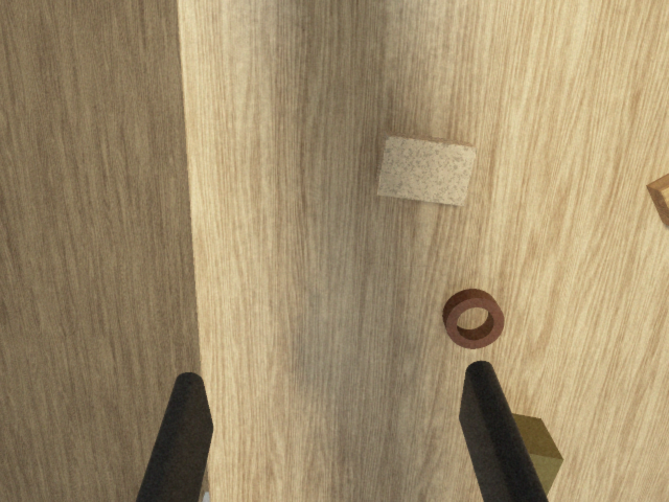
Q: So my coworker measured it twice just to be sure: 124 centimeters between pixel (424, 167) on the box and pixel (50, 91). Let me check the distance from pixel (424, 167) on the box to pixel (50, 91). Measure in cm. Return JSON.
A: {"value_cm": 124}
